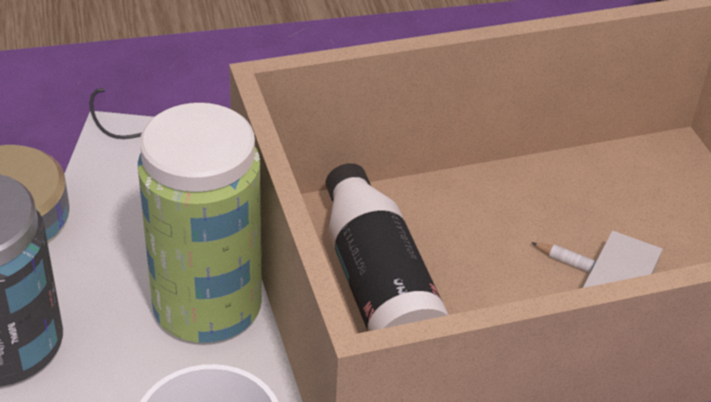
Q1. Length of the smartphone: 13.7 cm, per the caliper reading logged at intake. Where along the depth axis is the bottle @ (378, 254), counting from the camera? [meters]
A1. 0.798 meters

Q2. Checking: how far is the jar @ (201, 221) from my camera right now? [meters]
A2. 0.725 meters

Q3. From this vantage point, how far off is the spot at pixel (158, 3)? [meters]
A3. 2.249 meters

